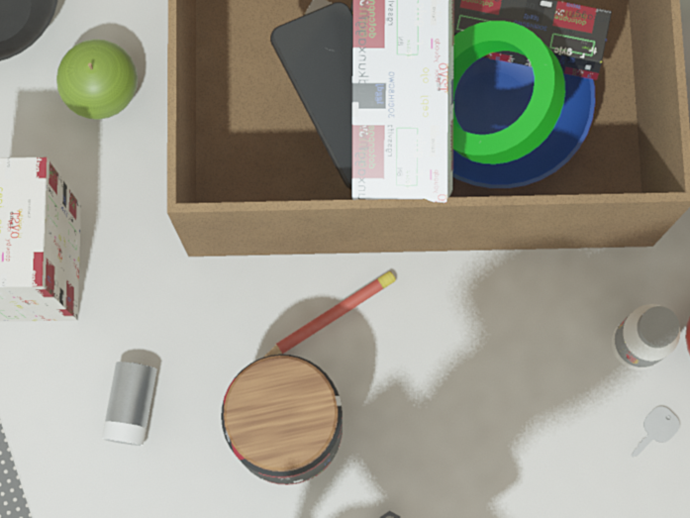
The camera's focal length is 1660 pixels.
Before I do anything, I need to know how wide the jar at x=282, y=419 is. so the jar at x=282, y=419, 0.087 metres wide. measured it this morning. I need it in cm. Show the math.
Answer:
Real size ~ 8.7 cm (from the question)
There's nothing to calculate: the width is 8.7 cm.
